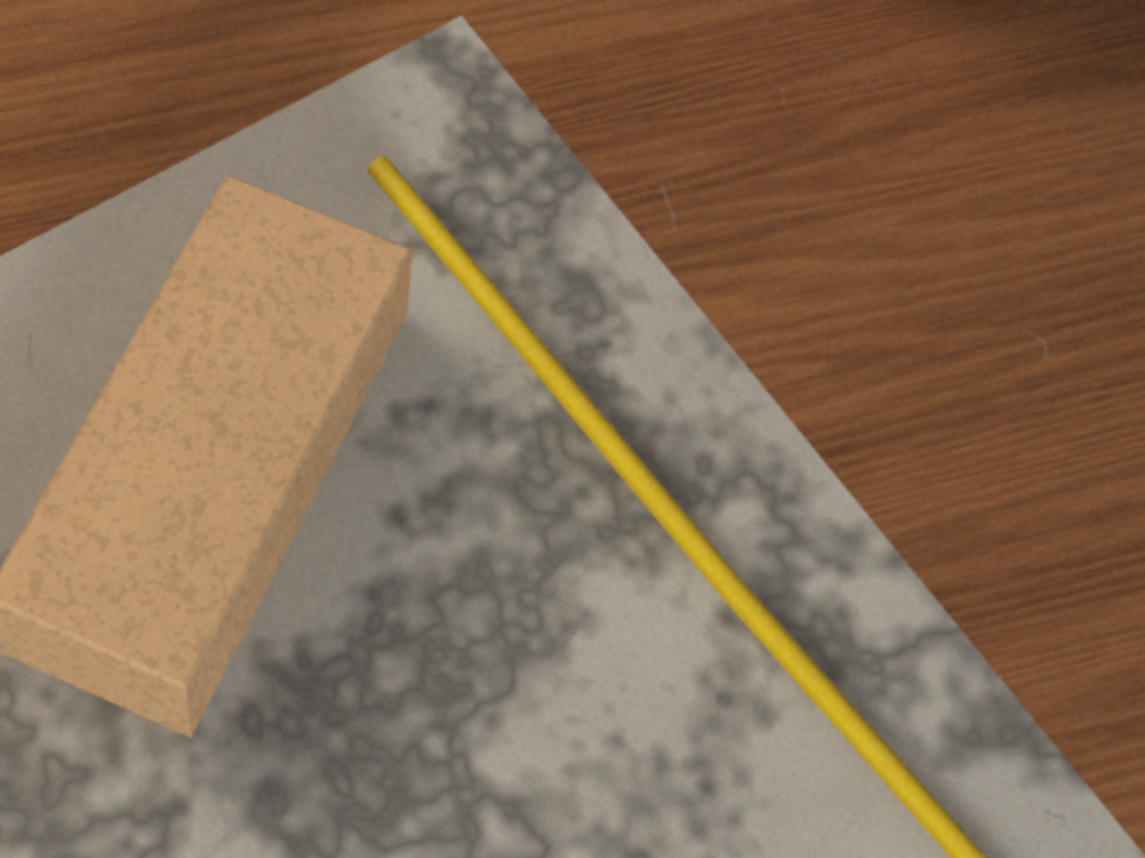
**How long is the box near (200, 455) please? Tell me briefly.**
The overall length of the box near (200, 455) works out to 4.3 inches.

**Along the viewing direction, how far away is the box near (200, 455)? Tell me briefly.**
The distance from the camera to the box near (200, 455) is 18 inches.

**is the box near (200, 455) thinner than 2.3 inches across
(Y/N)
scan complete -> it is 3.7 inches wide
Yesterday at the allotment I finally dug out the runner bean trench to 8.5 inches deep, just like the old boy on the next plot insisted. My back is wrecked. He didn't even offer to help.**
N.

